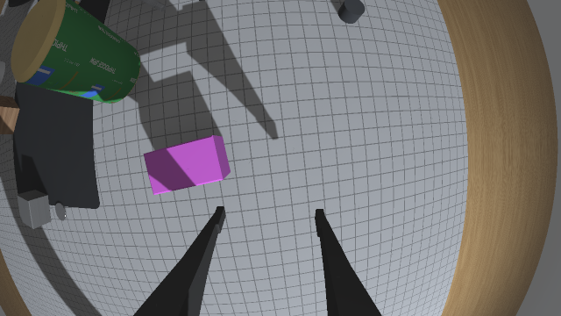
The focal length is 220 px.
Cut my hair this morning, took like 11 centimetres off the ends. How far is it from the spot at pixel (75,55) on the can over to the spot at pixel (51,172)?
19.9 centimetres or so.
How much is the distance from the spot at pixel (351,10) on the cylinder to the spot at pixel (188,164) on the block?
About 20.5 centimetres, straight-line.
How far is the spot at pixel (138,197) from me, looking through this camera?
It's about 19 centimetres away.
